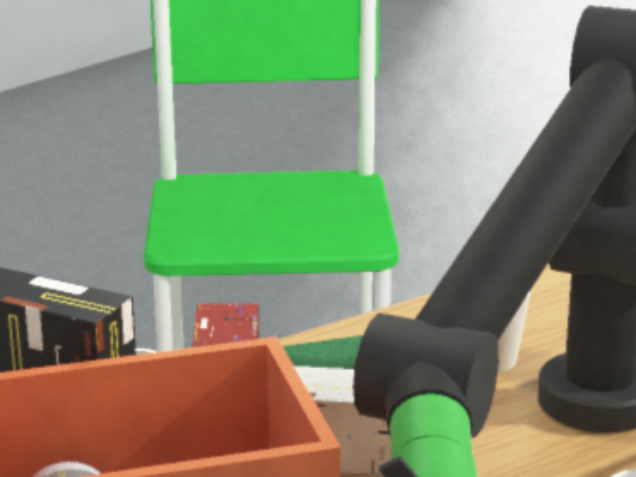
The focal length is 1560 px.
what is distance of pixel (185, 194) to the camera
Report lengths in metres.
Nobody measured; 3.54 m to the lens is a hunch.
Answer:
The distance from the camera to pixel (185, 194) is 2.929 metres.
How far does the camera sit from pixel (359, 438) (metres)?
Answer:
The camera is separated from pixel (359, 438) by 1.497 metres.
